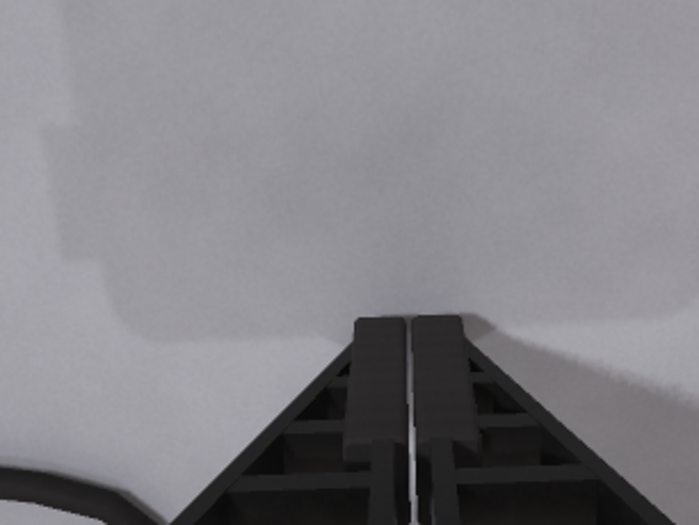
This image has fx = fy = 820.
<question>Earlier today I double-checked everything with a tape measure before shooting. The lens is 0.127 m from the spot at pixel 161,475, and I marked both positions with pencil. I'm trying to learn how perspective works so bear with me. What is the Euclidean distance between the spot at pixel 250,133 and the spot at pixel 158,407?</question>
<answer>0.043 m</answer>
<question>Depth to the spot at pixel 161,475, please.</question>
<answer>0.127 m</answer>
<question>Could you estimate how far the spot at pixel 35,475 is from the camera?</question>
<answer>0.125 m</answer>
